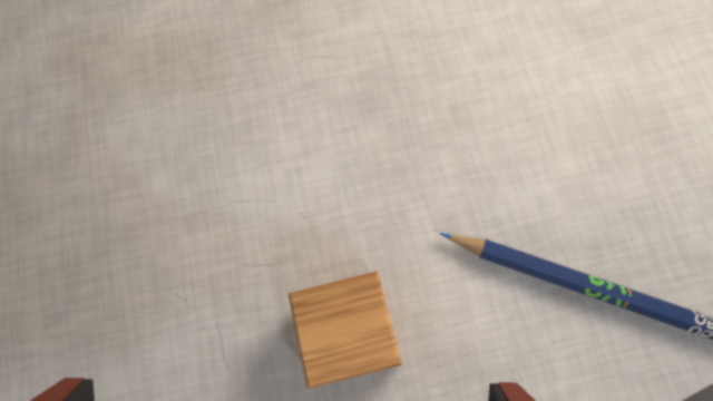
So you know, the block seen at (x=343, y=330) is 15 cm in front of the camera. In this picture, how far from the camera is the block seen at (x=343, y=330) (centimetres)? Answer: 15 cm
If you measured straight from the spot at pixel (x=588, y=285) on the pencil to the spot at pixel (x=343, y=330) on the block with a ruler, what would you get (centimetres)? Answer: 8.2 cm
